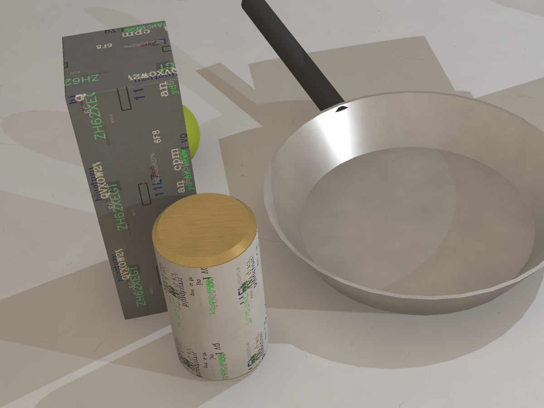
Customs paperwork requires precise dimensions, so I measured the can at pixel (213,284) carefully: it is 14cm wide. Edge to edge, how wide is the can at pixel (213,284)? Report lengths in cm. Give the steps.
Actual size ≈ 14.0 cm (from the question)
No estimate is needed, so the answer is 14.0 cm.
